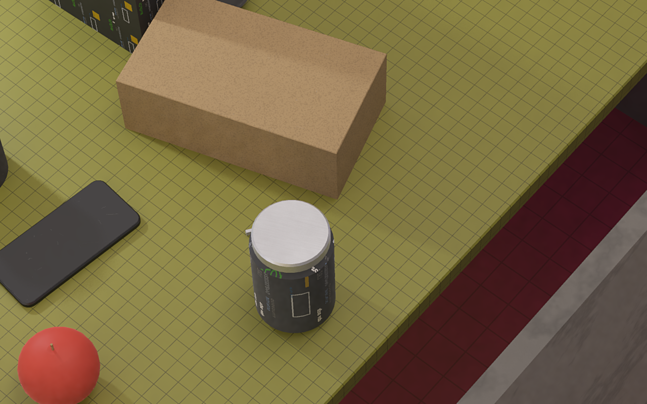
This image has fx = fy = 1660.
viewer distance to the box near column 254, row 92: 1.76m.
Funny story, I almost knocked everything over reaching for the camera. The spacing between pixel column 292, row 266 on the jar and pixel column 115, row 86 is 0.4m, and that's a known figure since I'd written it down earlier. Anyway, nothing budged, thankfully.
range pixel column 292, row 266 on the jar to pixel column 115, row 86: 0.4m.
